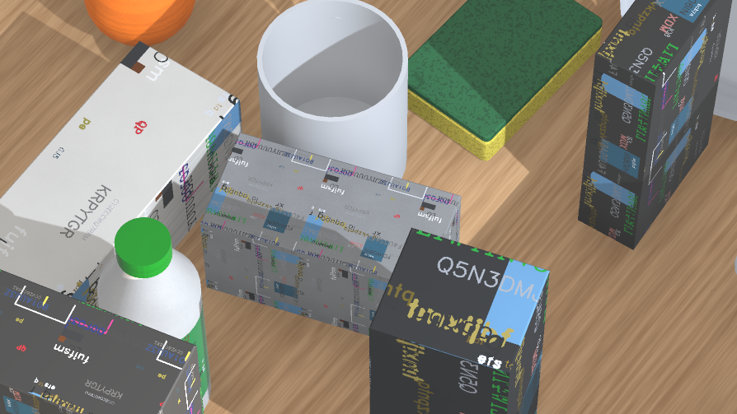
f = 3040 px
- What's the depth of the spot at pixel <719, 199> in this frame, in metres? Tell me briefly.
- Seen from the camera, the spot at pixel <719, 199> lies at a depth of 1.81 m.
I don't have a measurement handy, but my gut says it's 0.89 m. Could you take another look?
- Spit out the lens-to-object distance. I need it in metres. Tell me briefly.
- The z-distance from the camera to the spot at pixel <719, 199> is 1.81 m.
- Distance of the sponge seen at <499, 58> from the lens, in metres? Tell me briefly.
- The distance between the lens and the sponge seen at <499, 58> is 1.83 m.
